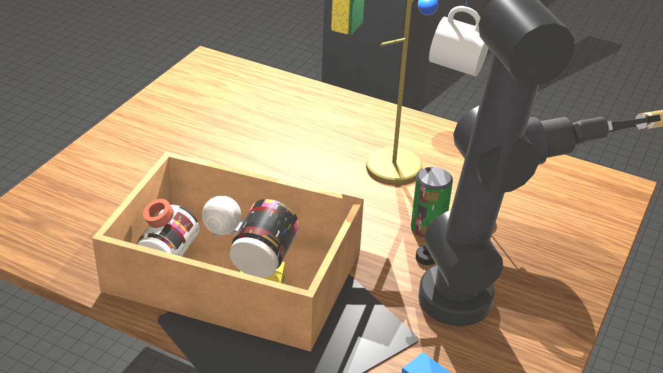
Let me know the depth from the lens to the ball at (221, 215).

Approx. 1.57 meters

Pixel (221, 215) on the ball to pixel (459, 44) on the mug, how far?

Approx. 0.51 meters

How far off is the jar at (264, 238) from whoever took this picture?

Approx. 1.49 meters

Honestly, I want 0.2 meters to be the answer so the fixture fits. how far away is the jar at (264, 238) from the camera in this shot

Approx. 1.49 meters

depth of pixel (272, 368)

Approx. 1.47 meters

